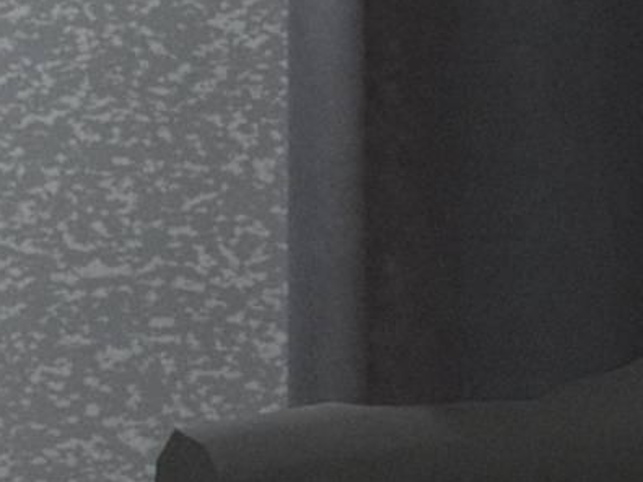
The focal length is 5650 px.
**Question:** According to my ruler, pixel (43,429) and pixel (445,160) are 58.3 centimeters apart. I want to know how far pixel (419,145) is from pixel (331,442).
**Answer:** approx. 6.8 centimeters

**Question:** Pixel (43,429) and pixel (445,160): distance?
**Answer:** 58.3 centimeters

